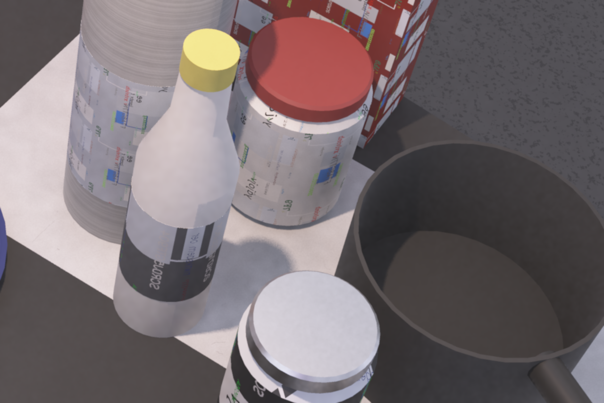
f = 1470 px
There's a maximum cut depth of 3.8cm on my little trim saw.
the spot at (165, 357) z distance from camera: 92cm
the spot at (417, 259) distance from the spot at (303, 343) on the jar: 24.7cm
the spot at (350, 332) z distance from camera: 78.2cm
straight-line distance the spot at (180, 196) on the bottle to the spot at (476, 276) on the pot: 26.8cm
